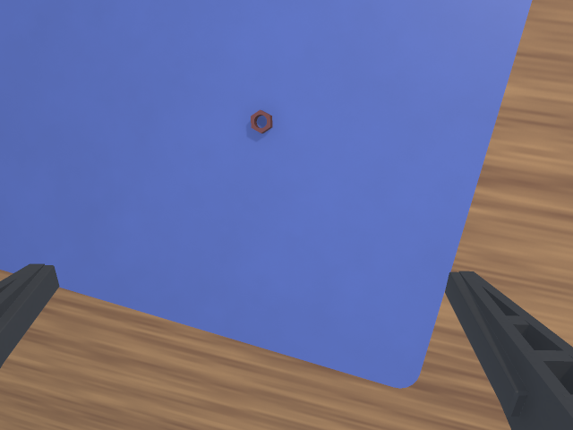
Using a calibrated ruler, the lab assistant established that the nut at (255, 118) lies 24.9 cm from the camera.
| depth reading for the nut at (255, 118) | 24.9 cm |
